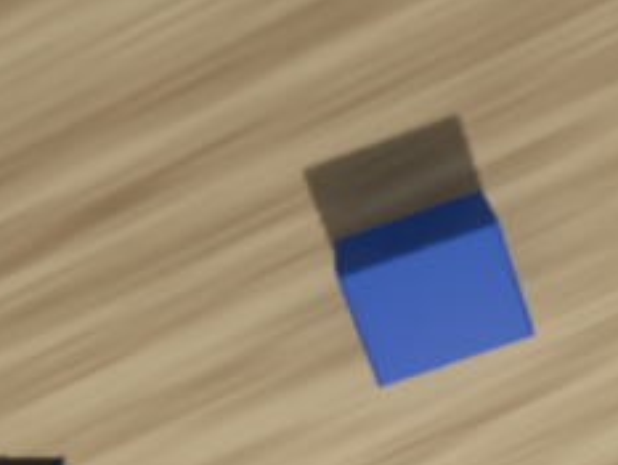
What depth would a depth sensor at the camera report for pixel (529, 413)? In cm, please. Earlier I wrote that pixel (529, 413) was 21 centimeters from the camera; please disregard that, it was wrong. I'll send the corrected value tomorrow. about 26.1 centimeters
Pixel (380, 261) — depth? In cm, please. about 22.5 centimeters
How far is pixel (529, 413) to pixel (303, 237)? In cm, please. about 7.1 centimeters
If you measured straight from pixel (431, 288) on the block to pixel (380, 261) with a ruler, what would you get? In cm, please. about 1.2 centimeters
